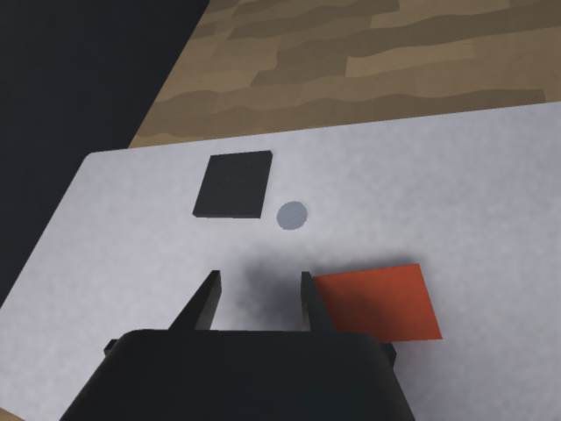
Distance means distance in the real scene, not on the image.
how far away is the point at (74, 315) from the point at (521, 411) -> 30.2 centimetres.
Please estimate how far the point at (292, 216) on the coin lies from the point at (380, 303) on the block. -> 8.4 centimetres.
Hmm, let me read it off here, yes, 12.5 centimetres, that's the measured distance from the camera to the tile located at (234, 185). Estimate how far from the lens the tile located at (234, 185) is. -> 12.5 centimetres.
